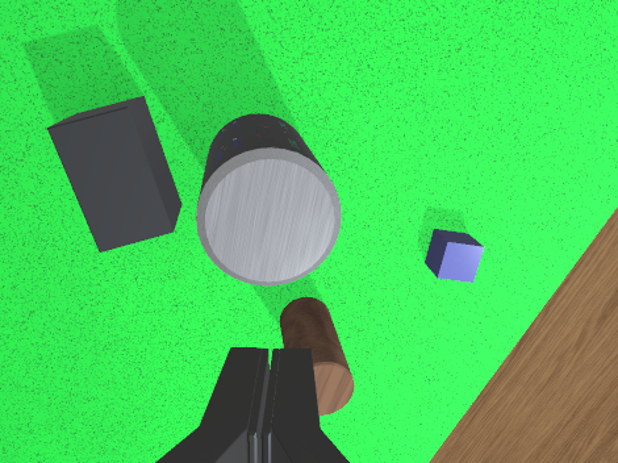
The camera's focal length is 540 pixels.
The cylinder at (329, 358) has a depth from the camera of 31.8 cm.
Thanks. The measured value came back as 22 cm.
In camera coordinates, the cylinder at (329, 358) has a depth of 22 cm.
